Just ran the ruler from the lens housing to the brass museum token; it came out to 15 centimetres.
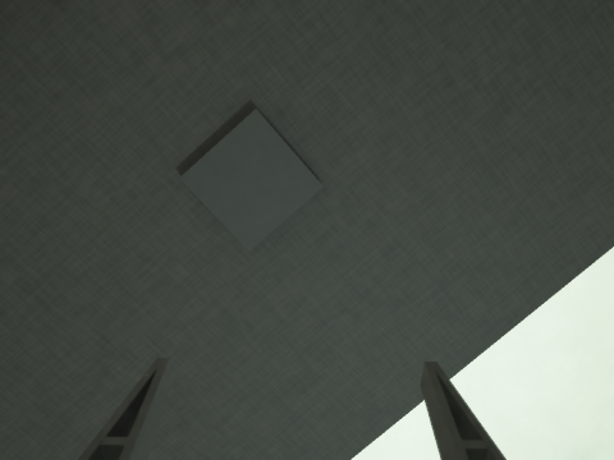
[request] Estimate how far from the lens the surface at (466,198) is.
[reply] about 26.1 centimetres
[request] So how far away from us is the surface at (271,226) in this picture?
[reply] about 24.6 centimetres
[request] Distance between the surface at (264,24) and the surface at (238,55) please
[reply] about 2 centimetres
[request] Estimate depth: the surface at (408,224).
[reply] about 26.1 centimetres
